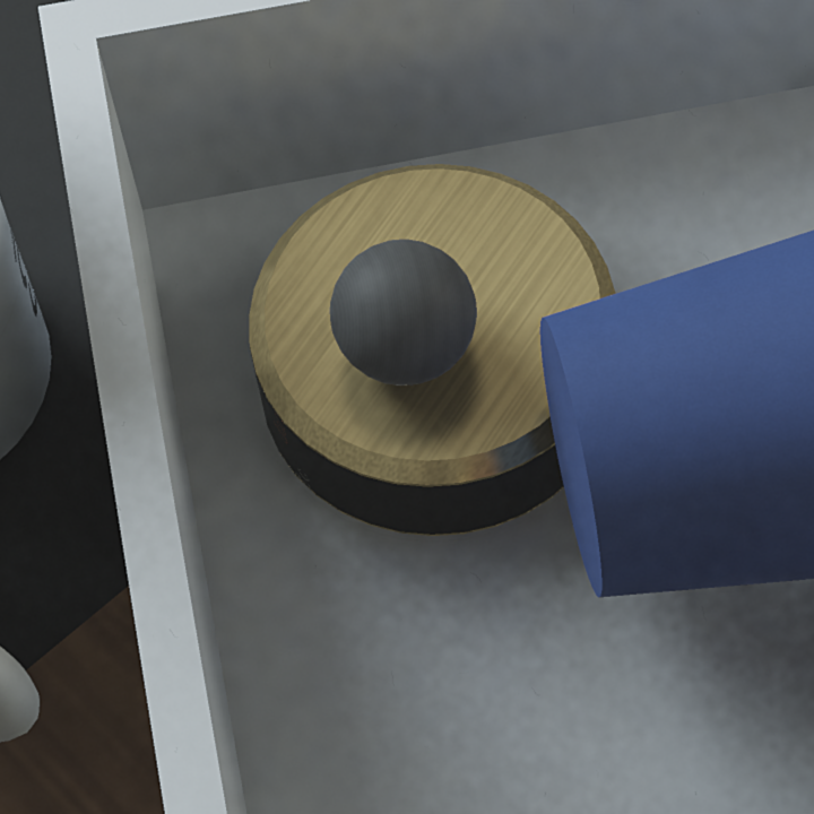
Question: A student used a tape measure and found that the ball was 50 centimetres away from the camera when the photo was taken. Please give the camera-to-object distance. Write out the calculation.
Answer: Distance = 50.0 cm (from the question)
Answer: 50.0 cm
